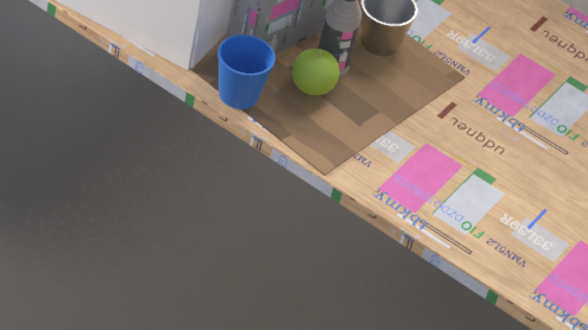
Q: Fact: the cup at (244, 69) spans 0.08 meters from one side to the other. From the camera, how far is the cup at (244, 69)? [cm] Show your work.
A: Physical size = 8.0 cm (given)
Opposite edges: (219, 71), (269, 71)
Size in the image = 269 - 219 = 50 px
Focal length ≈ 2210 px
Depth = focal length × physical size / size in the image = 2210 × 8.0 / 50 = 353.6 cm
